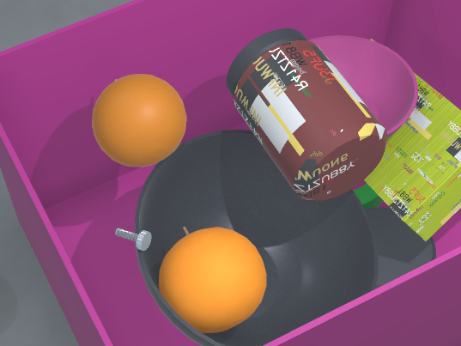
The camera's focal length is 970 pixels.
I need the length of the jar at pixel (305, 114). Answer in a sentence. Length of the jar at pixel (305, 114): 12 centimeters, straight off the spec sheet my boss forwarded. You said it's 12 centimeters.
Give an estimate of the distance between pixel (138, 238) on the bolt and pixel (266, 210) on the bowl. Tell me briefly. 14.6 centimeters
